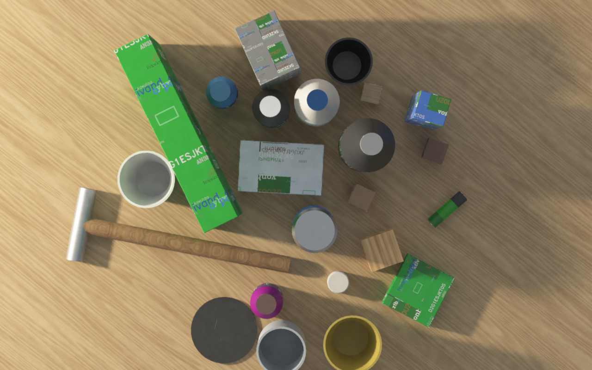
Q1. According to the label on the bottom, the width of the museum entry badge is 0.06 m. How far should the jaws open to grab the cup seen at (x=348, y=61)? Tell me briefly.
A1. Something like 0.07 m.

